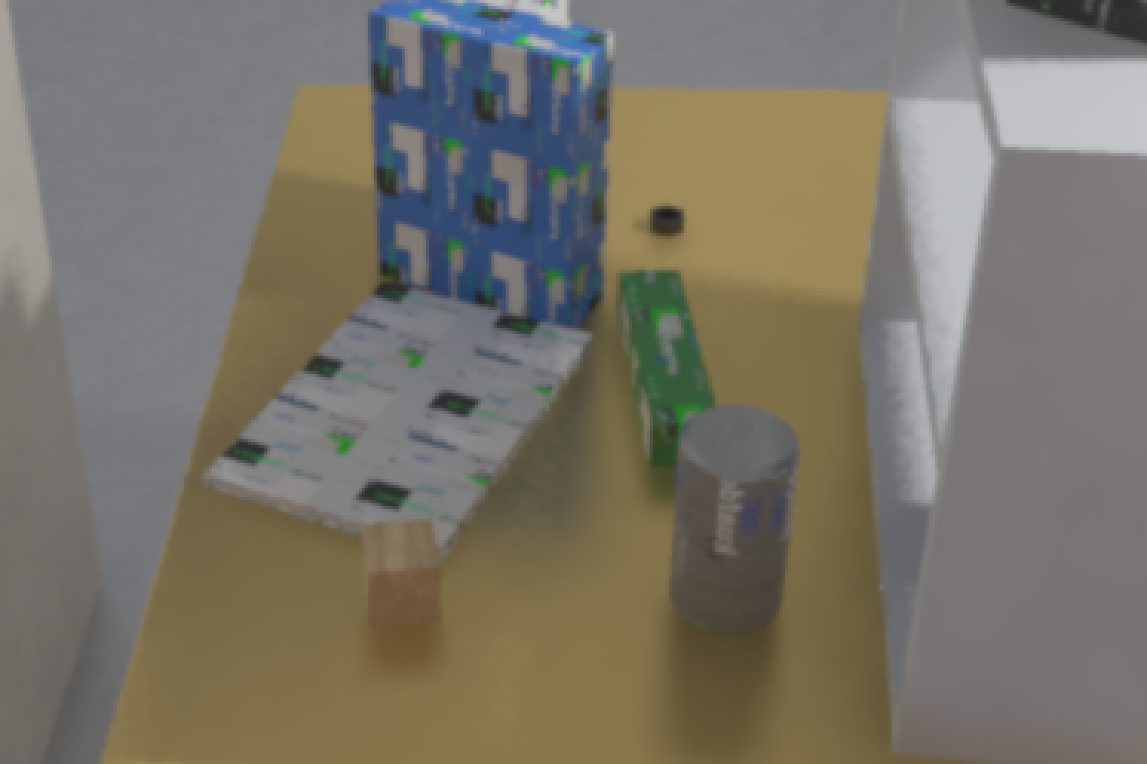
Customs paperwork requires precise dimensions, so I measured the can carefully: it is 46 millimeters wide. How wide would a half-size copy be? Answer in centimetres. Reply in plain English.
That comes to 2.3 centimeters.
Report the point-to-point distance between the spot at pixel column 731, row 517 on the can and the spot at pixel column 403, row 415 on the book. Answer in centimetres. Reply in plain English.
It comes to 21.2 centimeters.
